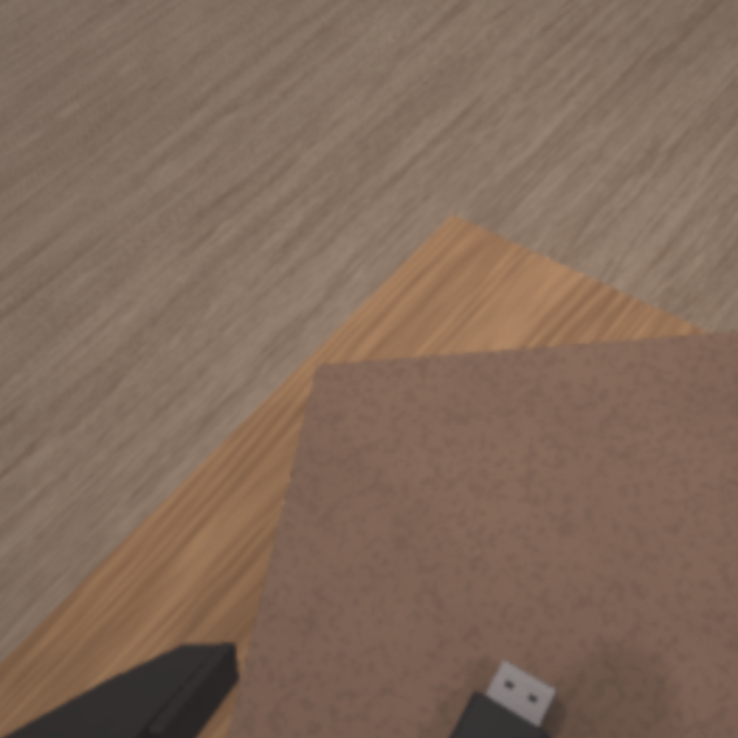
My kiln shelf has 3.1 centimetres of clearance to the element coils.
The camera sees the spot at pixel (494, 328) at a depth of 24.9 centimetres.
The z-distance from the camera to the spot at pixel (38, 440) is 171.5 centimetres.
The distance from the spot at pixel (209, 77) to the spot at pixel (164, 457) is 155.2 centimetres.
